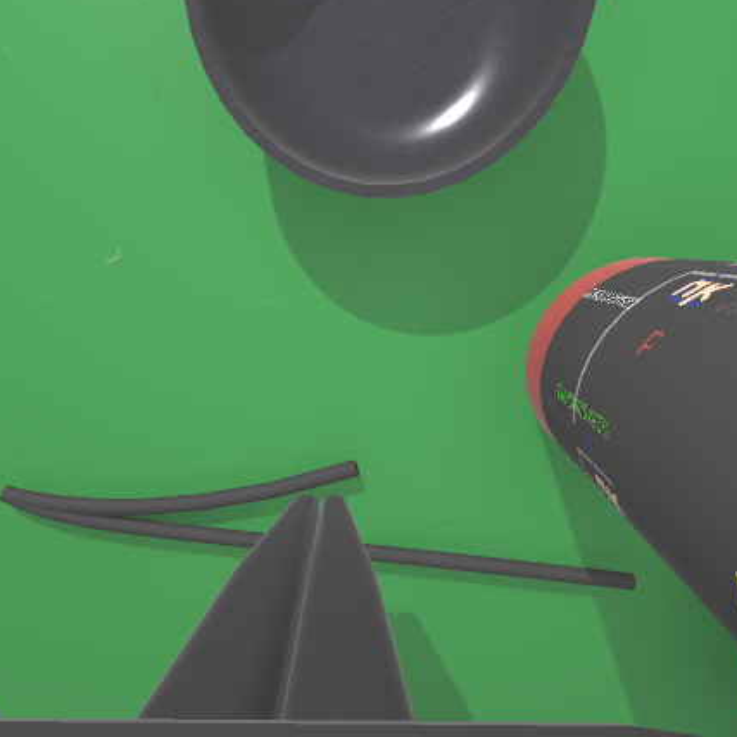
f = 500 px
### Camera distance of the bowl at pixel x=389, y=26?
Close to 0.131 metres.

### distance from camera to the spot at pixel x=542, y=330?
Estimated at 0.148 metres.

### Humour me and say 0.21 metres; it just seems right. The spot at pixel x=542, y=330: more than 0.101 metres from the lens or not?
Yes.

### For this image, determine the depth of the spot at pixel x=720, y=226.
Somewhere near 0.146 metres.

